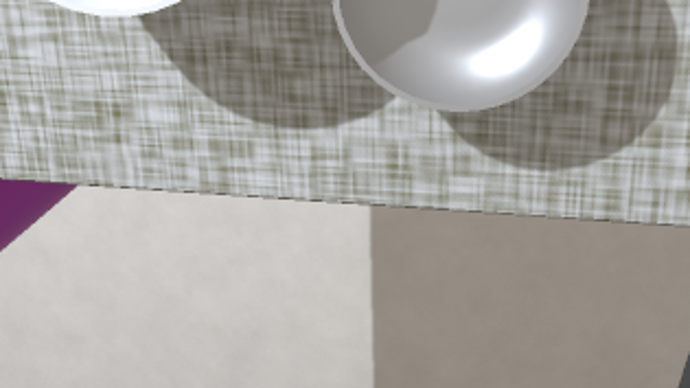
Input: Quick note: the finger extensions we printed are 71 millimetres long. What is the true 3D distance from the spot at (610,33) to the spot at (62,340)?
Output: 1275 millimetres.
